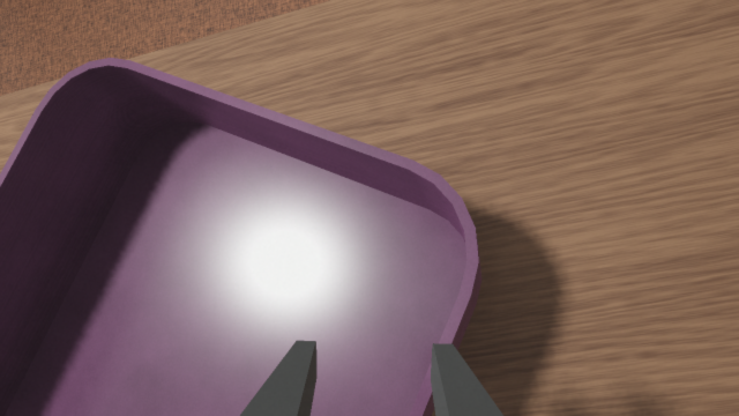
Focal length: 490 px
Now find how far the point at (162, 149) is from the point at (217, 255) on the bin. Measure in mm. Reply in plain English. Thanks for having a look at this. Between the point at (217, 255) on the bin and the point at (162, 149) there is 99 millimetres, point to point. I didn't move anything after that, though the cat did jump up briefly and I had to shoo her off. Straight line: 99 millimetres.
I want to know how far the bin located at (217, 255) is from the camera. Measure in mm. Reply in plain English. The camera is 340 millimetres from the bin located at (217, 255).
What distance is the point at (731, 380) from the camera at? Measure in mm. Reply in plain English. 257 millimetres from the camera.
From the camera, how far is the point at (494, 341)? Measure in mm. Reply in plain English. That's 288 millimetres.
